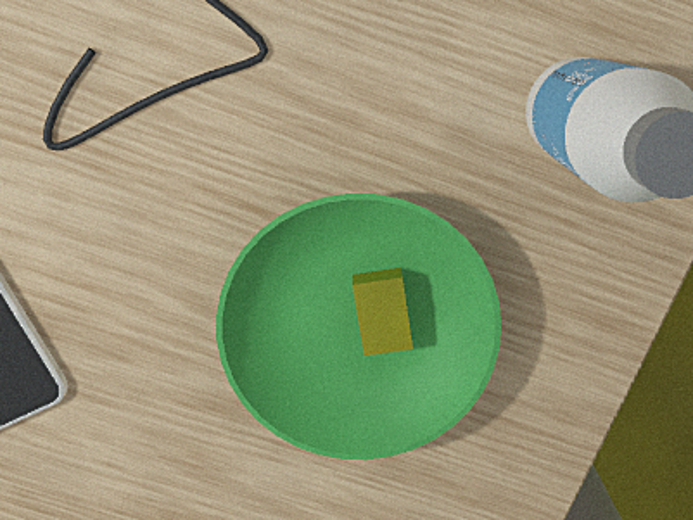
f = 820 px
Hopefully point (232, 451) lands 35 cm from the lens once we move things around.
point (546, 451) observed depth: 45.1 cm
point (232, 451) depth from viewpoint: 45.3 cm
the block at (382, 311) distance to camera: 40.6 cm
